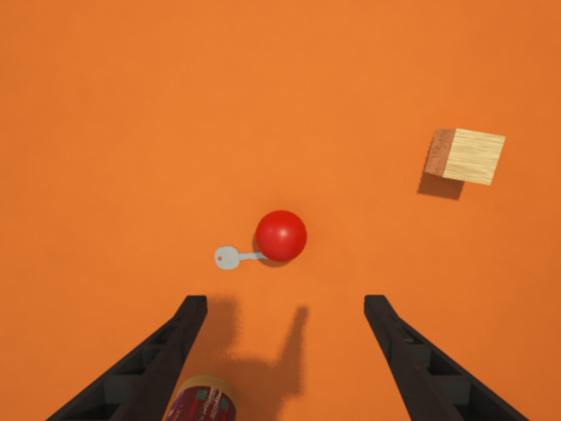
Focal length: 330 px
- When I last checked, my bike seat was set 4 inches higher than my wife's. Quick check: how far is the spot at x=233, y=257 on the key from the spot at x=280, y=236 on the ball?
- approx 2.7 inches
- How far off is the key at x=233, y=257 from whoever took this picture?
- I'd estimate 11.6 inches.
